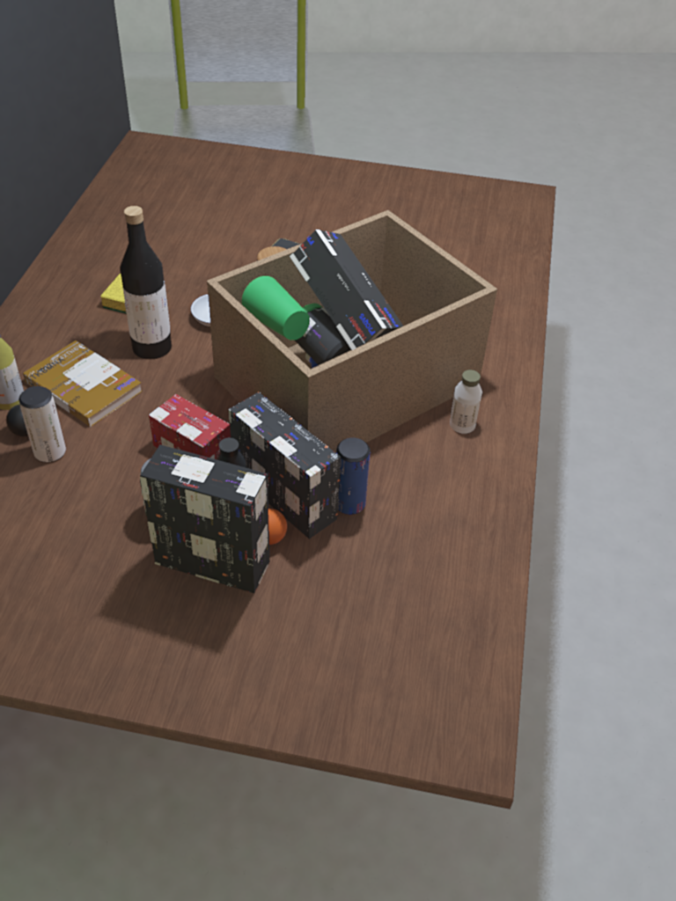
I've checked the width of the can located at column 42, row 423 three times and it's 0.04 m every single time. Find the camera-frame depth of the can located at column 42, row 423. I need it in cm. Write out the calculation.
True size ≈ 4.0 cm (as stated)
Edges: (26, 428), (57, 419)
Size in pixels = sqrt((57 - 26)^2 + (428 - 419)^2) = 32 px
Focal length ≈ 950 px
Depth = focal length * true size / size in pixels = 950 * 4.0 / 32 = 118.8 cm
